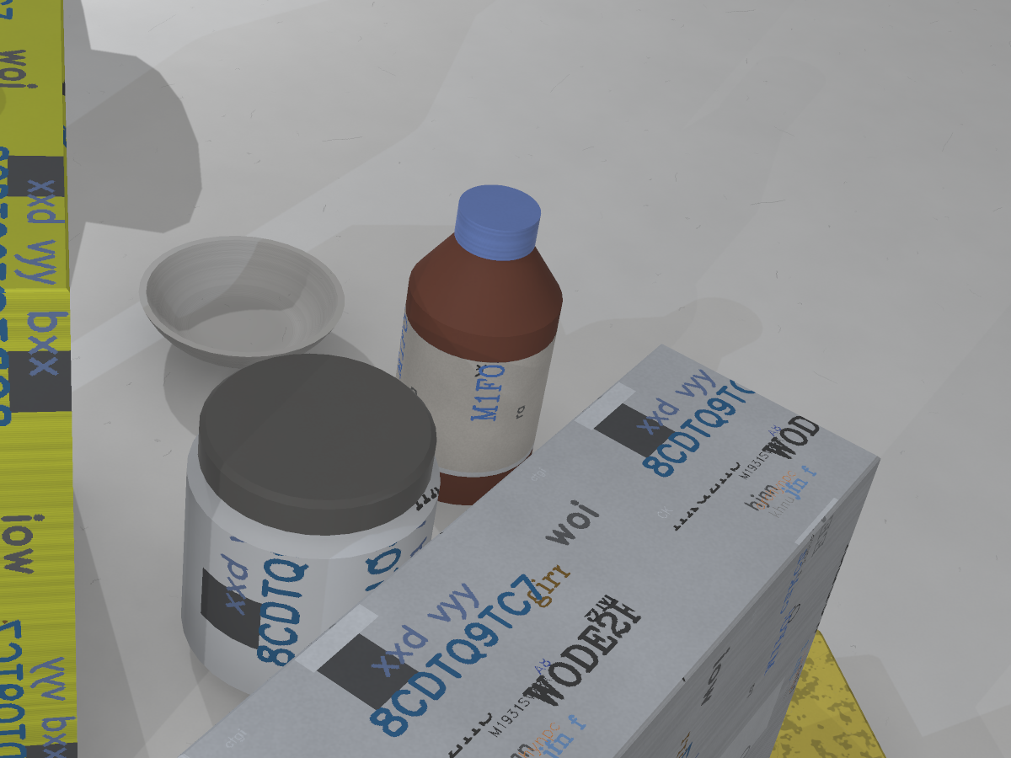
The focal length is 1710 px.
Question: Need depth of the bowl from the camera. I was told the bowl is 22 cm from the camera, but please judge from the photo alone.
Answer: Roughly 74.5 cm

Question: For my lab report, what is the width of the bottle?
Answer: Roughly 5.6 cm

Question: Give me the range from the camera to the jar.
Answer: Roughly 52.1 cm

